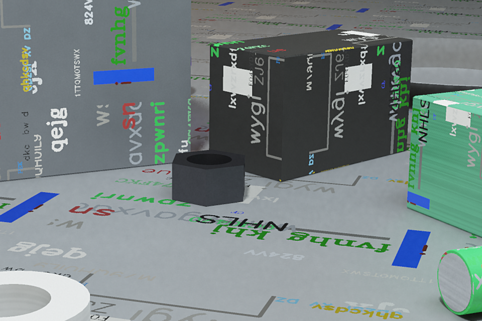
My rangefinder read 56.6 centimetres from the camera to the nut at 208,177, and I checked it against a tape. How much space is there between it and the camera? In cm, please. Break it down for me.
Depth = 56.6 cm (given)
So the depth is 56.6 cm.
